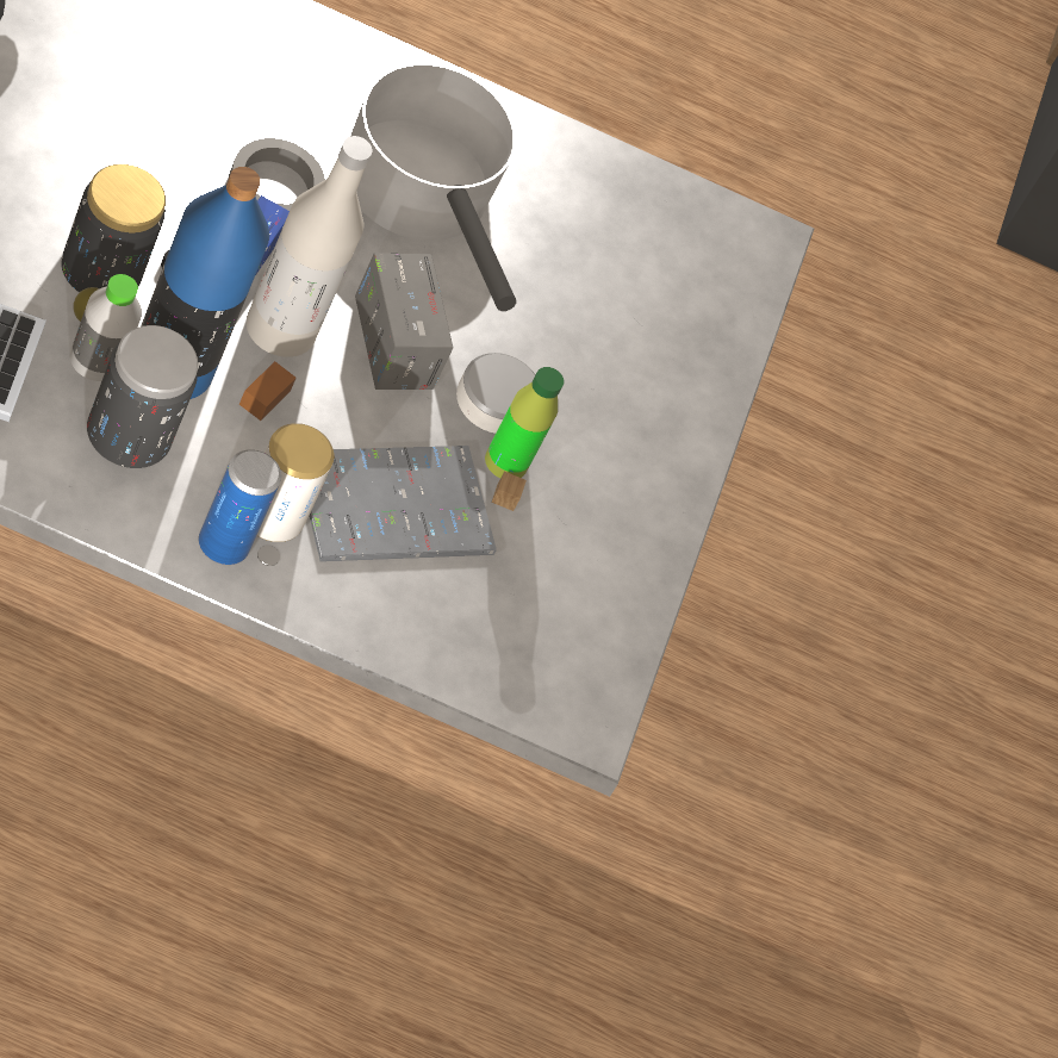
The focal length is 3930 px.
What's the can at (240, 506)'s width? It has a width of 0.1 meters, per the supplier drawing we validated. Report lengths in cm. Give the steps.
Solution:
Actual size = 10.0 cm (your figure)
There's nothing to calculate: the width is 10.0 cm.
